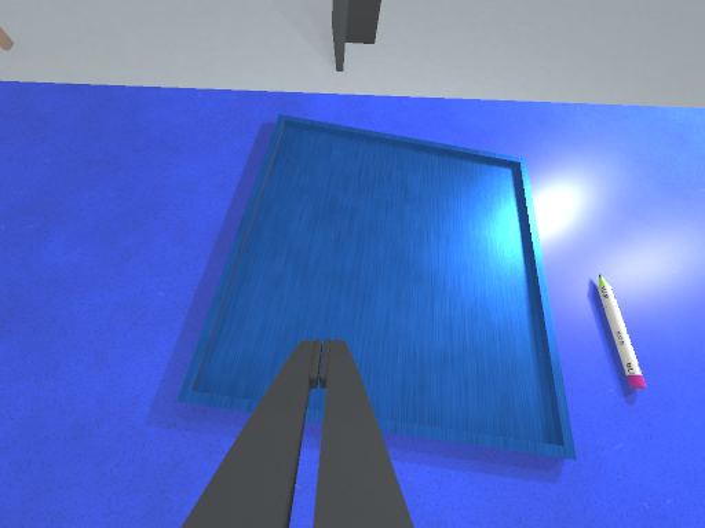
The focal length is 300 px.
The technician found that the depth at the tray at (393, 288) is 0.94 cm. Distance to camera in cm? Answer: I think there's been a mix-up: it looks like 27.3 cm, not 0.94 cm.
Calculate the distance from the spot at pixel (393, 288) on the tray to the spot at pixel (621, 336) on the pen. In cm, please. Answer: 20.8 cm.
